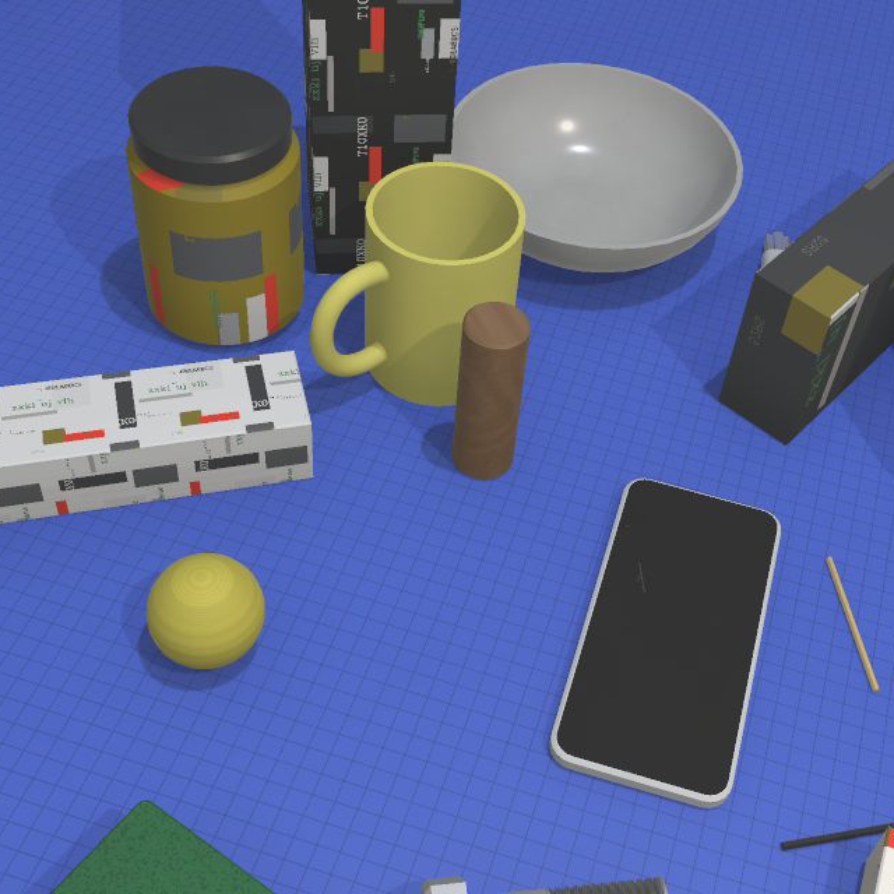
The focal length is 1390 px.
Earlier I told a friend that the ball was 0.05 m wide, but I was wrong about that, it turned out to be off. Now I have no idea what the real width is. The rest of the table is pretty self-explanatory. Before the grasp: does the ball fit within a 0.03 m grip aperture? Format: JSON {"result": false}
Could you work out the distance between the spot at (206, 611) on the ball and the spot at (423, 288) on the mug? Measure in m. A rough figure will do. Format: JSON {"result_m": 0.17}
